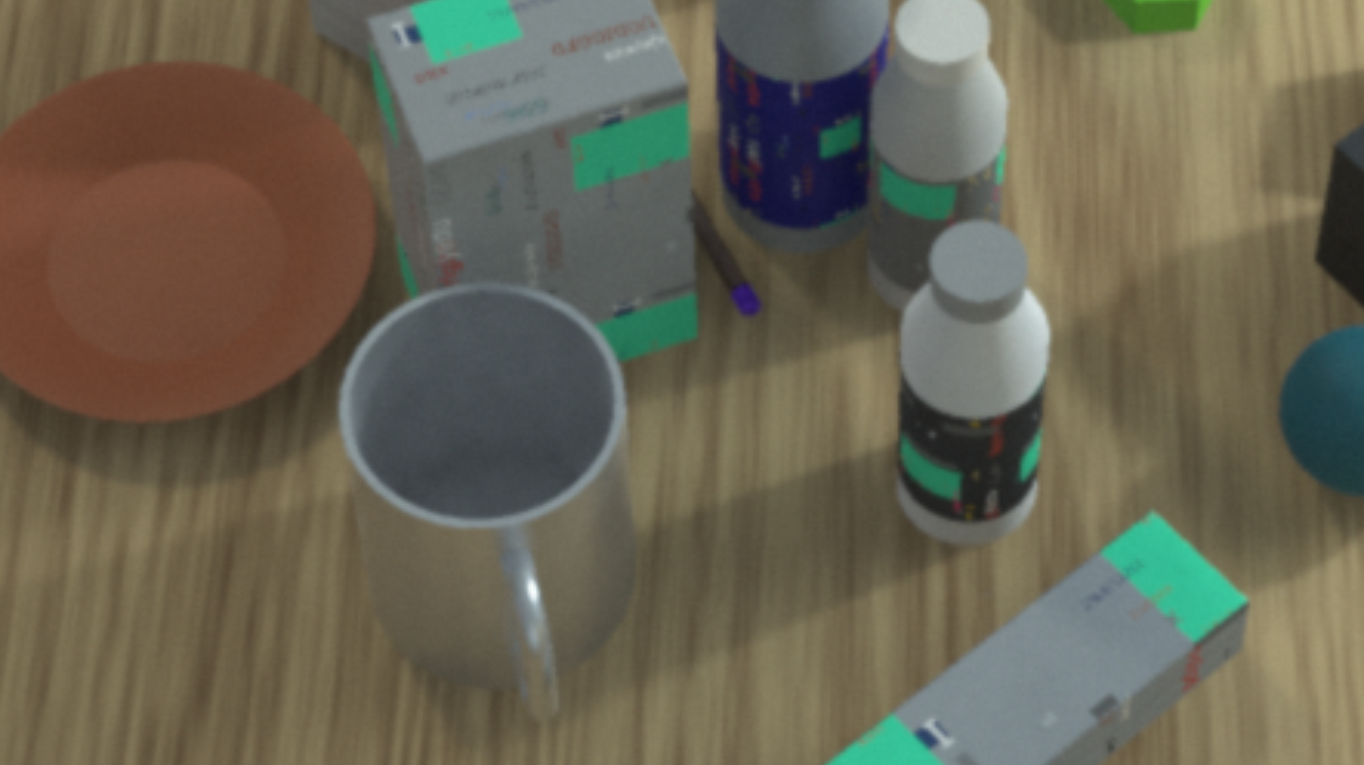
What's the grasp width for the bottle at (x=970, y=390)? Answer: 0.05 m
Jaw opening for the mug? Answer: 0.09 m
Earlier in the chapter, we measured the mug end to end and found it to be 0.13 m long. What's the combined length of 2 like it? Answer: 0.26 m
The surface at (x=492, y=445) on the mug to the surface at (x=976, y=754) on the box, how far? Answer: 0.2 m
